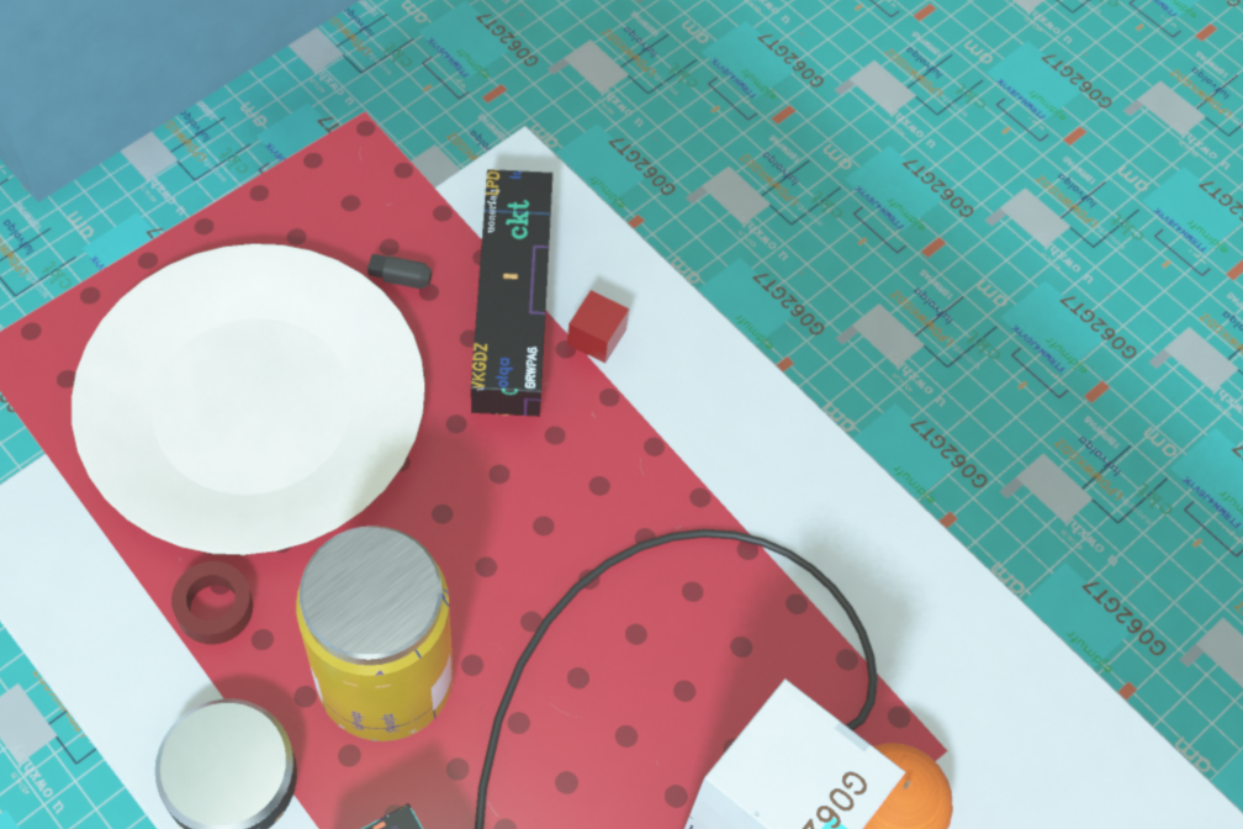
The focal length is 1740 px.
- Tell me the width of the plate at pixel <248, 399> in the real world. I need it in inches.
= 9.5
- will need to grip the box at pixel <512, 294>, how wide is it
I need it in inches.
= 1.9
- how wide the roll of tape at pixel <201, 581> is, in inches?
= 2
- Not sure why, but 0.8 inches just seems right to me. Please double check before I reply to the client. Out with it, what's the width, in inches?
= 2
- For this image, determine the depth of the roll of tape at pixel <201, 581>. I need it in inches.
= 45.3
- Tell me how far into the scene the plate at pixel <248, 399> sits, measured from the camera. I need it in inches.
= 48.1
